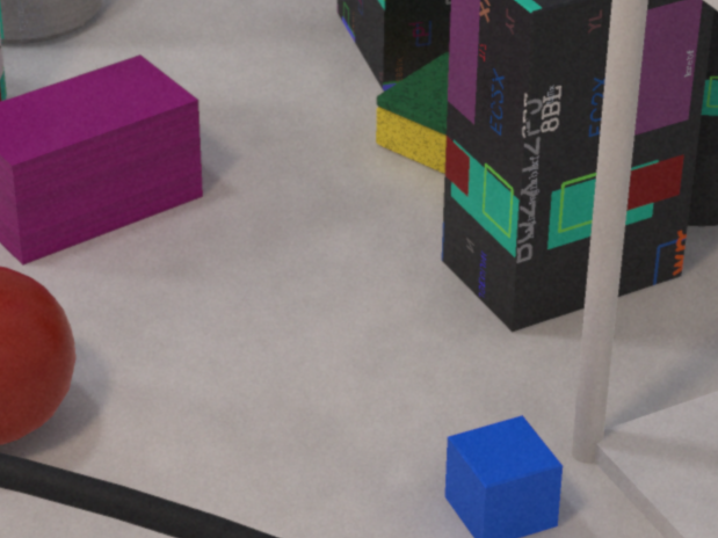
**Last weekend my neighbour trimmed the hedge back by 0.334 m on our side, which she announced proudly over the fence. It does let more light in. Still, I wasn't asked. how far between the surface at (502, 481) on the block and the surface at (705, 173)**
0.247 m.

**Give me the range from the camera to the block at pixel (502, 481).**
0.789 m.

